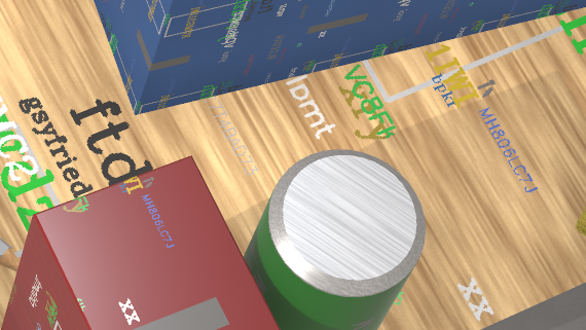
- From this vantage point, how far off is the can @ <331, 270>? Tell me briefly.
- Looks like 95.6cm.
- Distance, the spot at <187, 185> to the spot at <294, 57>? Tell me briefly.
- Just about 15cm.
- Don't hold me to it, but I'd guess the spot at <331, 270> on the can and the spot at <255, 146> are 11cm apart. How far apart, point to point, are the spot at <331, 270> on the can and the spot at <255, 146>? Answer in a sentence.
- That's roughly 17.2cm.
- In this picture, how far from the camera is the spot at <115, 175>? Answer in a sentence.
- The depth is 110.4cm.
